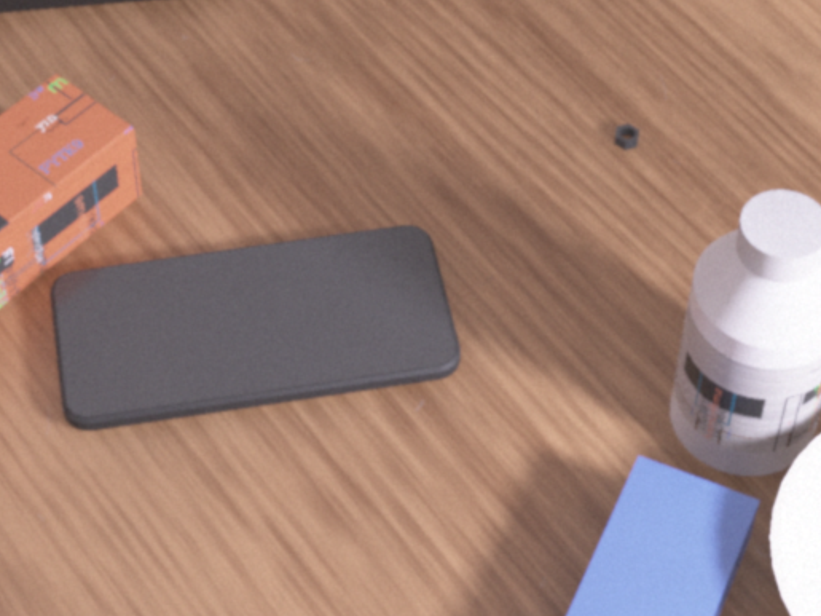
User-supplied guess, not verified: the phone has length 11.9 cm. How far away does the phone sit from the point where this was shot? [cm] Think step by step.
Real size ≈ 15.0 cm
Edges: (56, 354), (446, 300)
Size in pixels = √((446 - 56)² + (354 - 300)²) = 394 px
Focal length ≈ 2210 px
Distance = focal length × real size / size in pixels = 2210 × 15.0 / 394 = 84.1 cm
